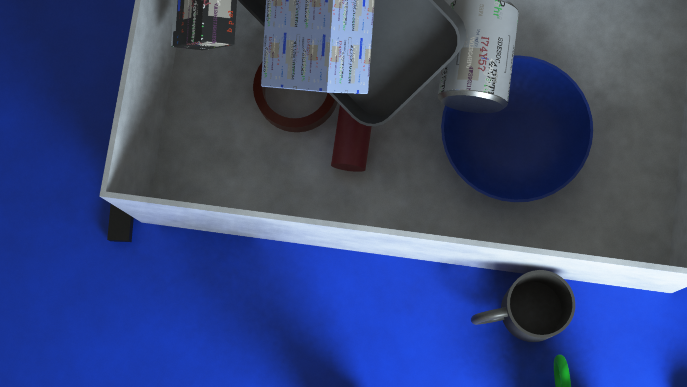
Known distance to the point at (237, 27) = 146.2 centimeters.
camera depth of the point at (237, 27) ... 146.2 centimeters.
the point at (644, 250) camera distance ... 137.3 centimeters.
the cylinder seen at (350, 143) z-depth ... 137.8 centimeters.
